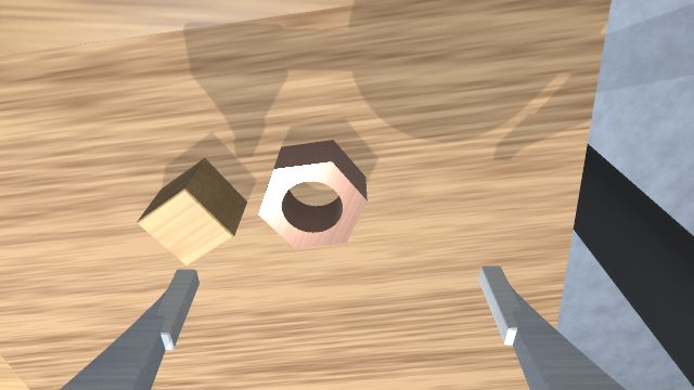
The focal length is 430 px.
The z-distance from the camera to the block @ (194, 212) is 17 cm.
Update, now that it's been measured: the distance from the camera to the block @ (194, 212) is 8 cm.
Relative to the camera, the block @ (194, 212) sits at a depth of 8 cm.
